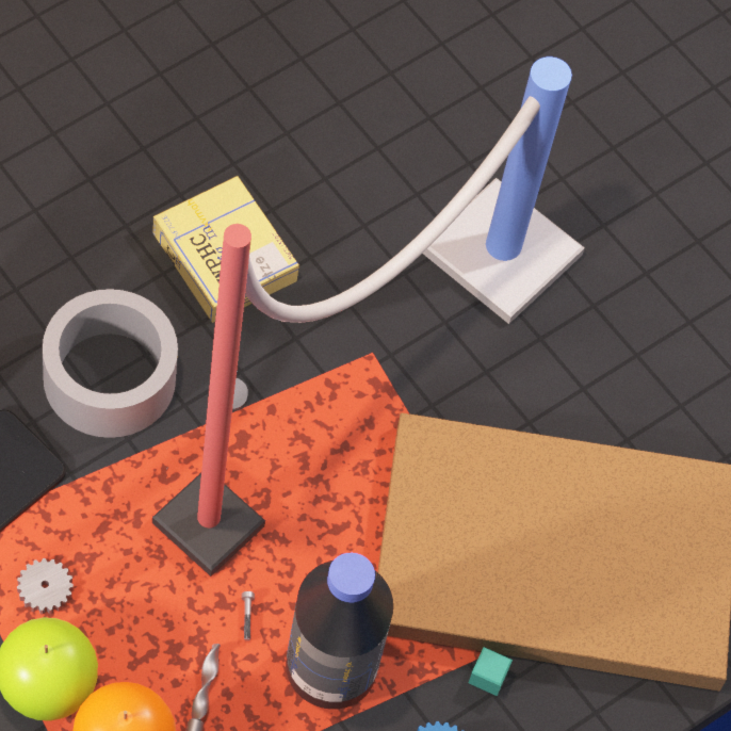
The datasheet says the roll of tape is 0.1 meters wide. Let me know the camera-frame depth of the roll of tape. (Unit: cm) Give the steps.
Actual size ≈ 10.0 cm (from the question)
Edges: (43, 363), (176, 363)
Size in the image = 176 - 43 = 133 px
Focal length ≈ 2670 px
Depth = focal length * actual size / size in the image = 2670 * 10.0 / 133 = 200.8 cm
